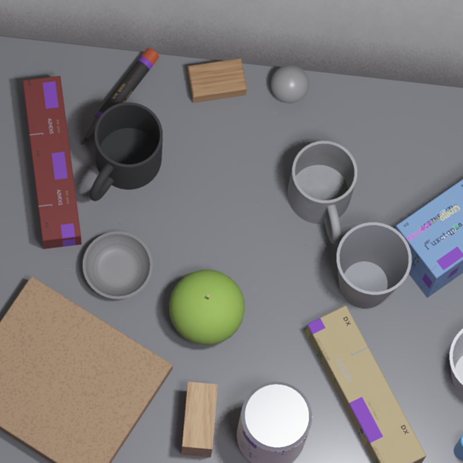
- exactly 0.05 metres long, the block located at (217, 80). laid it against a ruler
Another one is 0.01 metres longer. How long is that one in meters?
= 0.06
